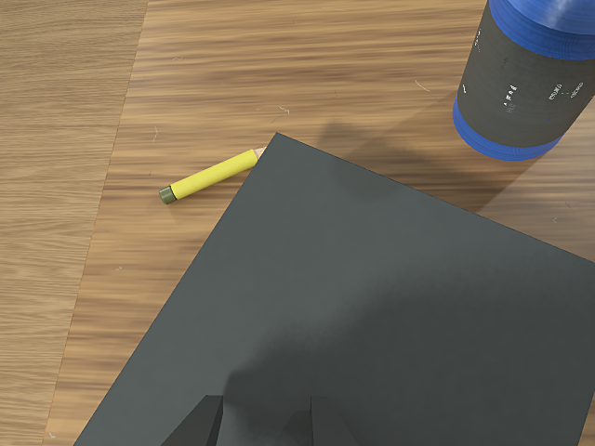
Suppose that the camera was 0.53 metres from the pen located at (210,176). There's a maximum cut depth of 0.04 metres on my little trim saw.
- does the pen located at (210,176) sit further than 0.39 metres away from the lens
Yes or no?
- yes
